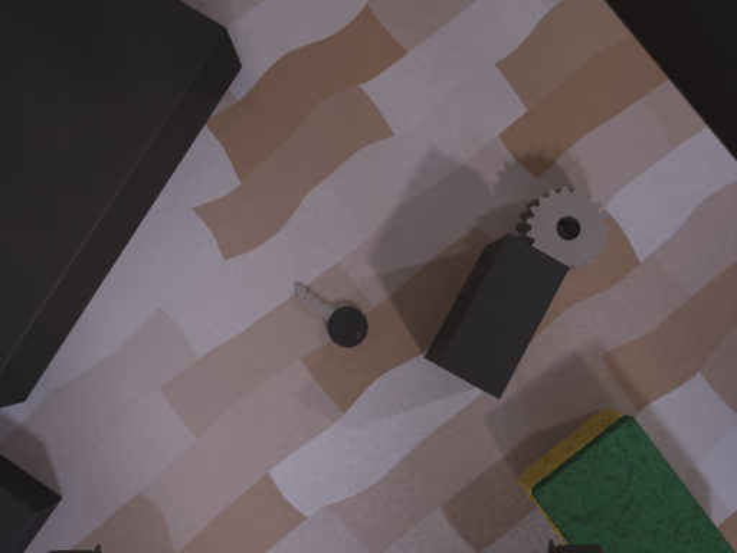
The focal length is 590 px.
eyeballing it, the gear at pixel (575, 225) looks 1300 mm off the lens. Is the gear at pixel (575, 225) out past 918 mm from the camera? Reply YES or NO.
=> NO
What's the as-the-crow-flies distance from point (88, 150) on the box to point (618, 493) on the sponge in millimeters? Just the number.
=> 283
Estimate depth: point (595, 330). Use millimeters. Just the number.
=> 304
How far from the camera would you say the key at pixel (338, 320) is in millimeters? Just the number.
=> 296
